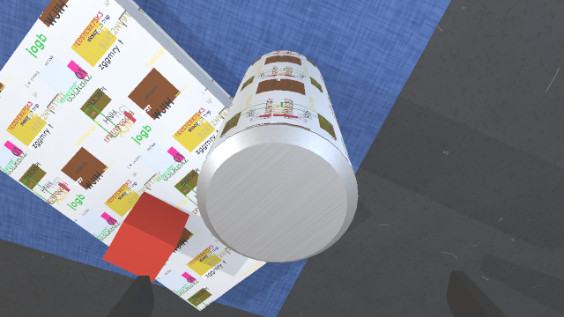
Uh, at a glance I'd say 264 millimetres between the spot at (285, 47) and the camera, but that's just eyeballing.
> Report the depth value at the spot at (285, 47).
225 millimetres
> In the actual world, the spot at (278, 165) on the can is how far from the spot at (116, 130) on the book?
156 millimetres
